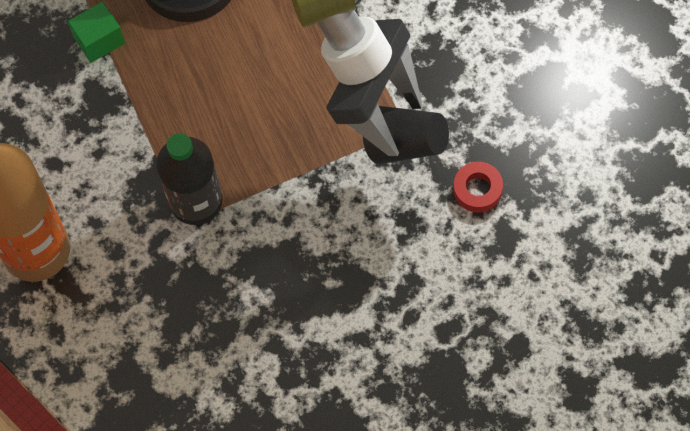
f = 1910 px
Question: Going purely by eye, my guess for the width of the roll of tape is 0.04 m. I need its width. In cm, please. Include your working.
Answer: Distance ~ 240.5 cm
Opposite edges: (454, 187), (502, 187)
Size in pixels = 502 - 454 = 48 px
Real size = distance * size in pixels / focal length = 240.5 * 48 / 1910 = 6.0 cm
